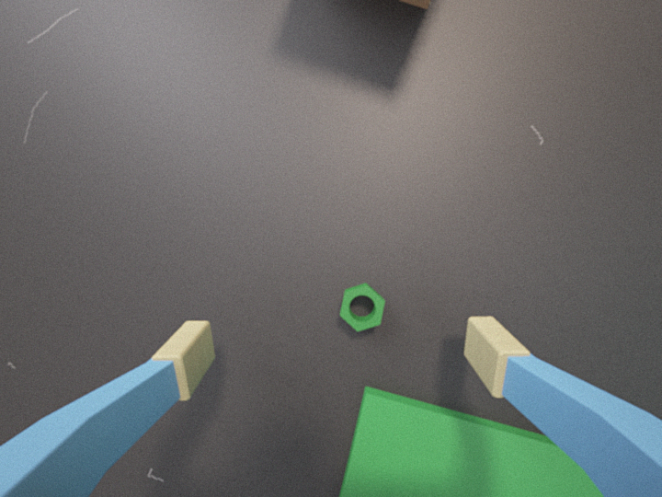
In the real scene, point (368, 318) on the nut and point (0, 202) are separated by 18.1 cm, point to point.
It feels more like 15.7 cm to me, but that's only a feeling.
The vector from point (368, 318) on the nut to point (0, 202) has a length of 18.1 cm.
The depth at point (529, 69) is 11.5 cm.
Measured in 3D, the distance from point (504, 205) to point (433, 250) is 3.3 cm.
